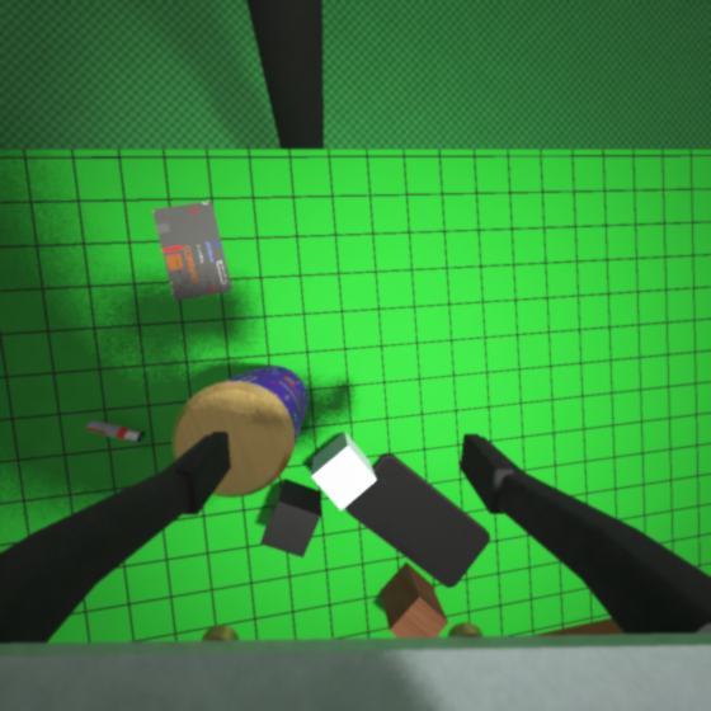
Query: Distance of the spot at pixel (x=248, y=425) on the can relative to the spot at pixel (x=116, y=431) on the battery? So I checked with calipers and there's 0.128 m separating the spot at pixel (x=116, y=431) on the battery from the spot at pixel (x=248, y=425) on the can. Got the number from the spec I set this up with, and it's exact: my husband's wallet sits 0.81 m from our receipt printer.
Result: I get 0.128 m.
